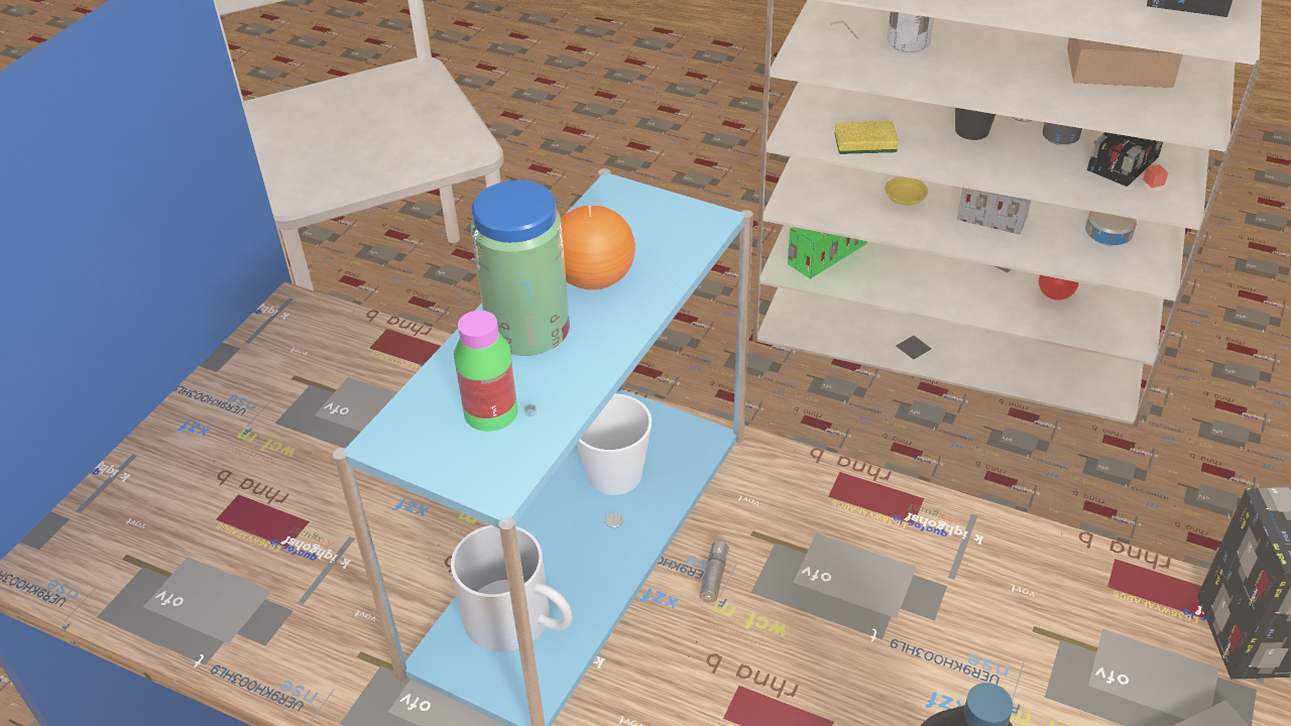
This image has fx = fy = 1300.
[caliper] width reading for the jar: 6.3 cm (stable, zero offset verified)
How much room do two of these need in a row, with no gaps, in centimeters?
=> 12.6
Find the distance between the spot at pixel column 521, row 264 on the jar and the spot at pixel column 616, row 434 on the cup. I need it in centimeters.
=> 37.6
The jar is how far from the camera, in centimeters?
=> 92.7
